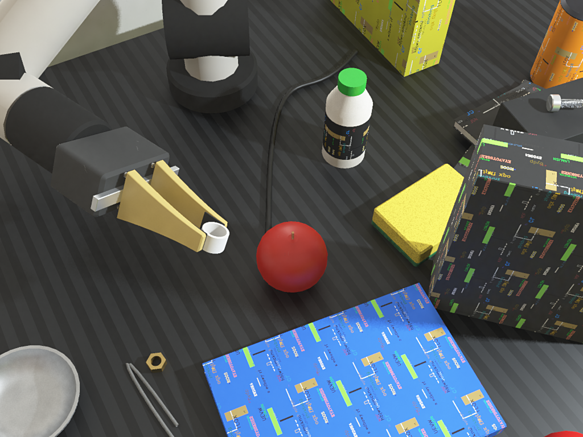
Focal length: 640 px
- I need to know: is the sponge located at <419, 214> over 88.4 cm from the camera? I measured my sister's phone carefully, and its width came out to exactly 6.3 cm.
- no
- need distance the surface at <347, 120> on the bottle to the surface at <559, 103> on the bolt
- 23.1 cm
